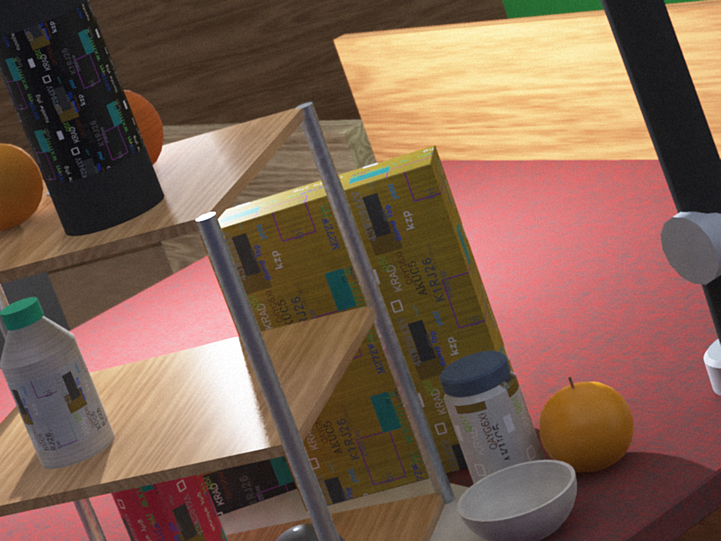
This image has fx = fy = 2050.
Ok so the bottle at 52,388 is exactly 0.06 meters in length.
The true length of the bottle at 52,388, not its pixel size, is 0.06 meters.
